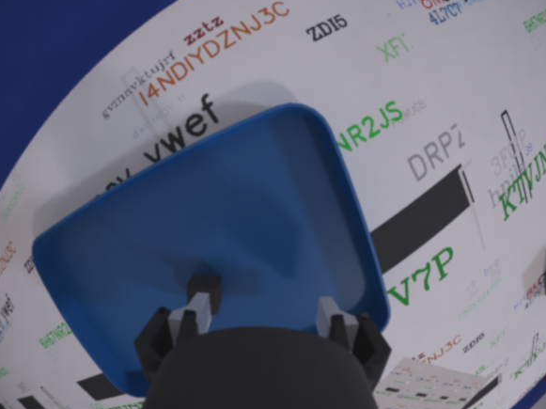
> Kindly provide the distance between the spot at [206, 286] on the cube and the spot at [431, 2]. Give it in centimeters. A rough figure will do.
28
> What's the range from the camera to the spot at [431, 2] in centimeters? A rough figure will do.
14
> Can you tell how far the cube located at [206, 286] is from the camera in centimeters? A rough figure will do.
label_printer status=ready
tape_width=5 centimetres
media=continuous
16
